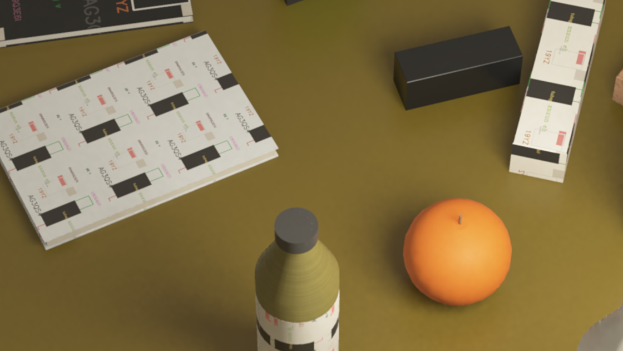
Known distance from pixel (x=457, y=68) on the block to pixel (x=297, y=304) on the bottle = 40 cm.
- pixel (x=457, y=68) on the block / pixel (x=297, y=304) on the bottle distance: 40 cm.
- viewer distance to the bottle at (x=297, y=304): 182 cm.
